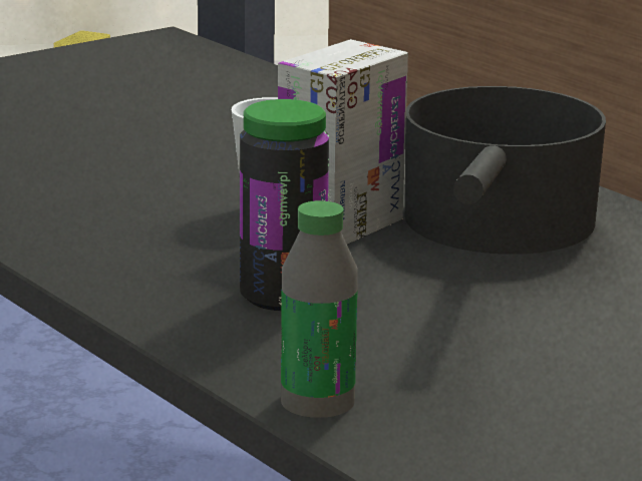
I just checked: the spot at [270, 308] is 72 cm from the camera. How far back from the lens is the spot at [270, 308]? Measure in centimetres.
72
